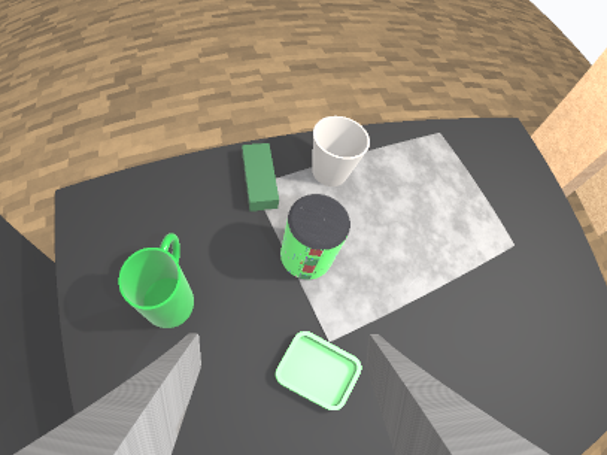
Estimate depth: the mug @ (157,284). 466 mm
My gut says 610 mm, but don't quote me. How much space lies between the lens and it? 466 mm
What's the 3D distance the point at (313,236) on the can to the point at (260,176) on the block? 172 mm
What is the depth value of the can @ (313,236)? 410 mm
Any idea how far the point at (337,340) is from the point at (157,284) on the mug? 258 mm
